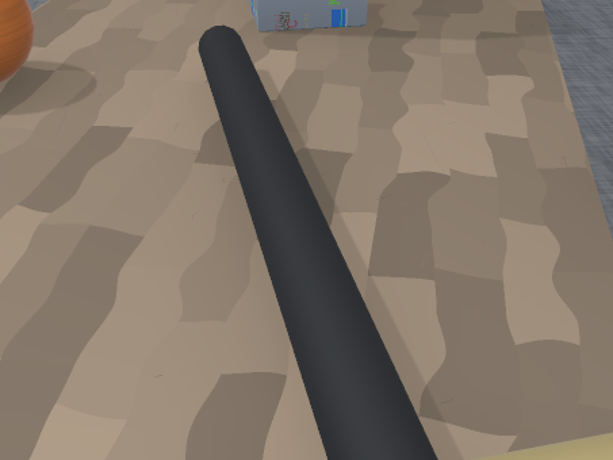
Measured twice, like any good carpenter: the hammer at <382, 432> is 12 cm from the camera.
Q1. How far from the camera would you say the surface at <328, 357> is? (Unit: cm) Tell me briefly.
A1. Depth: 13.6 cm.

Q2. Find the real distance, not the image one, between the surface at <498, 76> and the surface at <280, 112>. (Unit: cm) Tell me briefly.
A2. 9.5 cm

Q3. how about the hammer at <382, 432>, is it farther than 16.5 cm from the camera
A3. no

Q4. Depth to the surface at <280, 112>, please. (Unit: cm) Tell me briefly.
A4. 26.6 cm.

